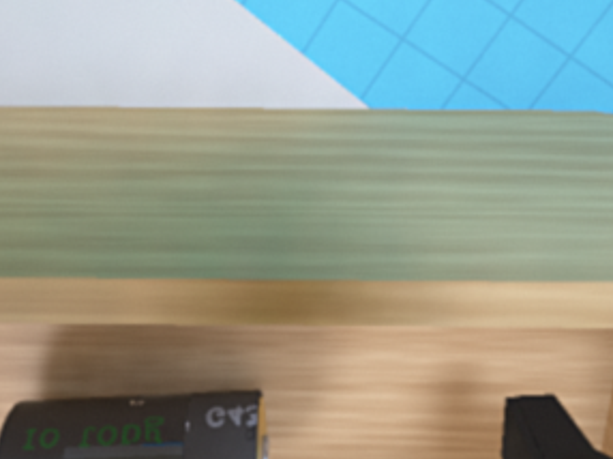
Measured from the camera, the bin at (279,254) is 108 mm away.
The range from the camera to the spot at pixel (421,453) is 214 mm.
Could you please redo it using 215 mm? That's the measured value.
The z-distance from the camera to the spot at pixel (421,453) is 215 mm.
